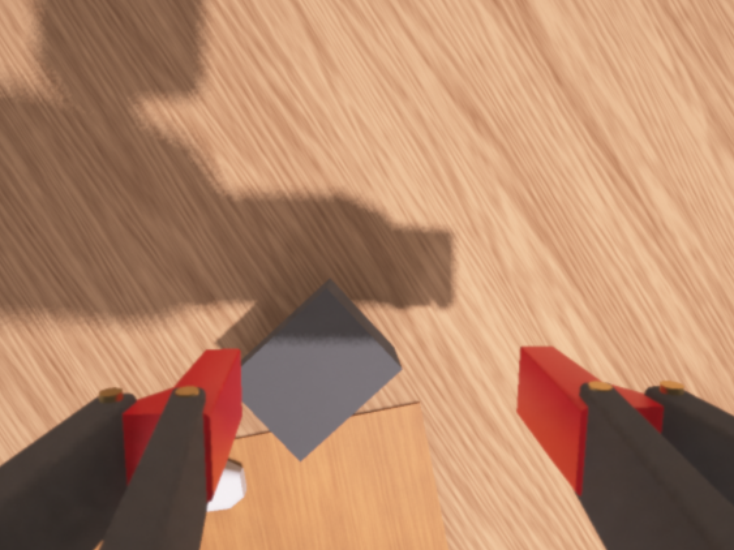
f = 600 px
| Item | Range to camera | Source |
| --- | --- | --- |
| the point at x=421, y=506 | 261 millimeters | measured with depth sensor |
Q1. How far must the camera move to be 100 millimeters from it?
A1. 161 millimeters

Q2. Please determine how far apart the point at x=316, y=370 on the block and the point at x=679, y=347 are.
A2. approximately 159 millimeters

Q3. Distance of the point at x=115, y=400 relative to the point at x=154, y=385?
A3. approximately 145 millimeters

